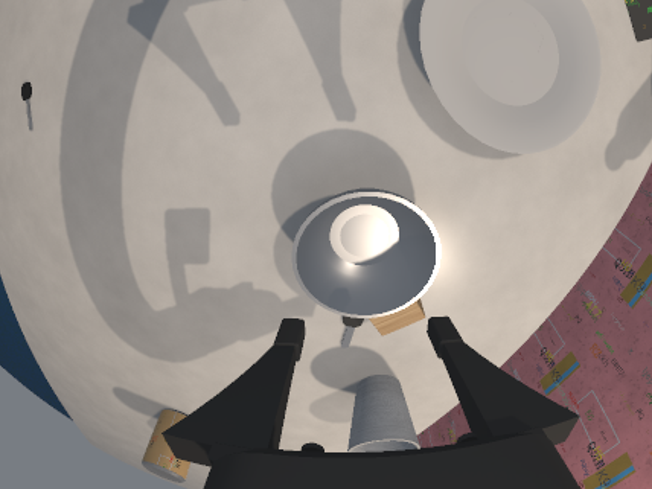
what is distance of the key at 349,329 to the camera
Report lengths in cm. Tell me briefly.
Measured from the camera, the key at 349,329 is 27.8 centimeters away.

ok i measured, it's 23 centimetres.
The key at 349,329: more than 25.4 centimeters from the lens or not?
no

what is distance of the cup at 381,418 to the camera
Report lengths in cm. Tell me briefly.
The camera is separated from the cup at 381,418 by 21.6 centimeters.

